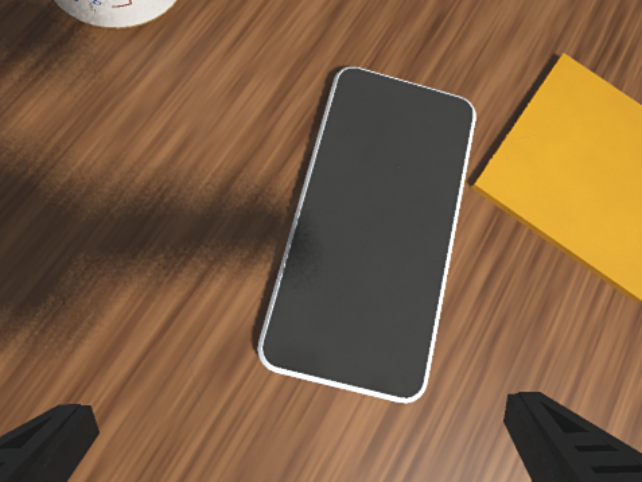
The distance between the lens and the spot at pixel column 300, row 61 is 8.9 inches.
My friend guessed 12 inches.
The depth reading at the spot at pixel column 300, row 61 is 8.9 inches.
